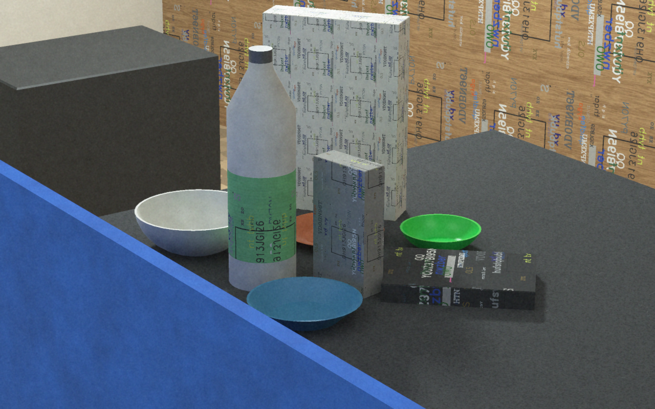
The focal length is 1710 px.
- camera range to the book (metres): 2.17
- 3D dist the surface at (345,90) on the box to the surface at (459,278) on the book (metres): 0.37
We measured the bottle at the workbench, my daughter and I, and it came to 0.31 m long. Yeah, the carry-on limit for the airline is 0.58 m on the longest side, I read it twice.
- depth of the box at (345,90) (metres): 2.44
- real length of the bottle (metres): 0.31
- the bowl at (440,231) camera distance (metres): 2.42
